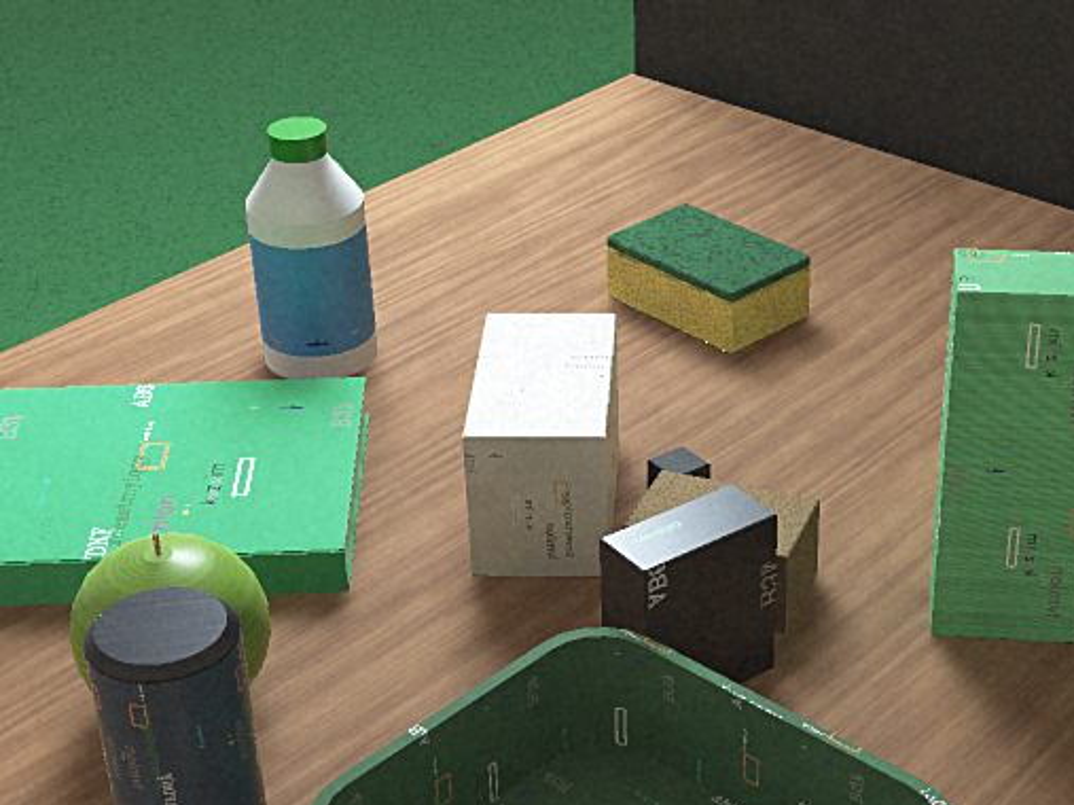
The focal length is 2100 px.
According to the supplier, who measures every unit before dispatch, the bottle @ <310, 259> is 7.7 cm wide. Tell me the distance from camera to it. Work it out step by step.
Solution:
Physical span = 7.7 cm (as stated)
Endpoints: (250, 253), (368, 242)
Span in pixels = √((368 - 250)² + (253 - 242)²) = 119 px
Depth = focal length · physical span / span in pixels = 2100 · 7.7 / 119 = 135.9 cm
